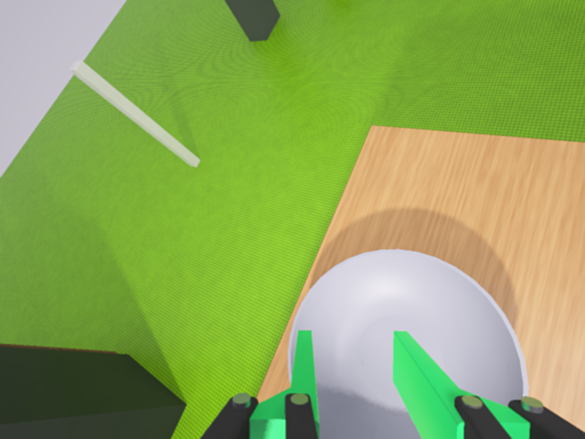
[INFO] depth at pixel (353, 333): 0.327 metres
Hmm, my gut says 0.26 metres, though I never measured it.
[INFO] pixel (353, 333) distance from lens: 0.327 metres
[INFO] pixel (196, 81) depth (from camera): 2.413 metres
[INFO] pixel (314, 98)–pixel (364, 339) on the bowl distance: 1.678 metres
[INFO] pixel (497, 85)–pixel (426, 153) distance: 1.301 metres
